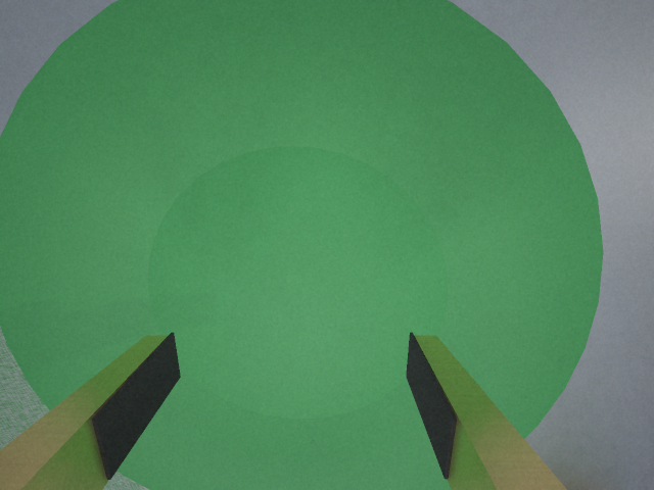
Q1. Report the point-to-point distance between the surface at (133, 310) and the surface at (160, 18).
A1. Approximately 0.116 meters.

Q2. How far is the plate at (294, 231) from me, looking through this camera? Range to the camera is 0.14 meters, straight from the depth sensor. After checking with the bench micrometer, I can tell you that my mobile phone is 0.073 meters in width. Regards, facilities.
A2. You said it's 0.14 meters.

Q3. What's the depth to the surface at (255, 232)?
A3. Depth: 0.14 meters.

